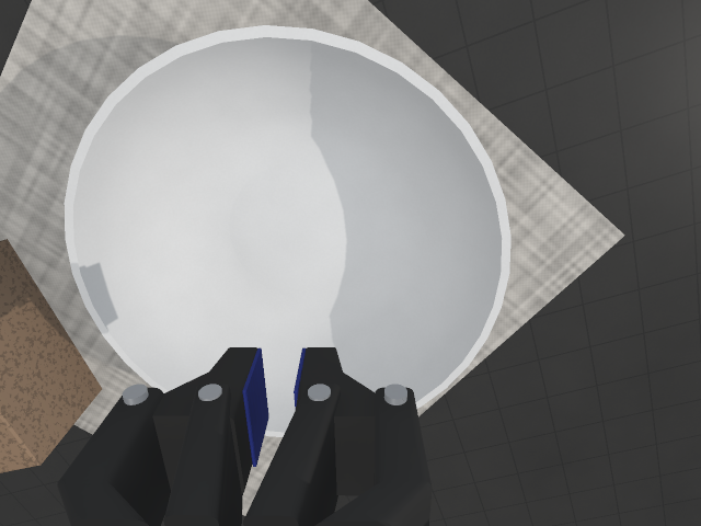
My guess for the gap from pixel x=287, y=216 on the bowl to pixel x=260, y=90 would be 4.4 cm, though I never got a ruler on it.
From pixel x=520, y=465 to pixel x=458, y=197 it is 17 cm.
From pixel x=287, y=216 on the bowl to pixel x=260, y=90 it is 5.2 cm.
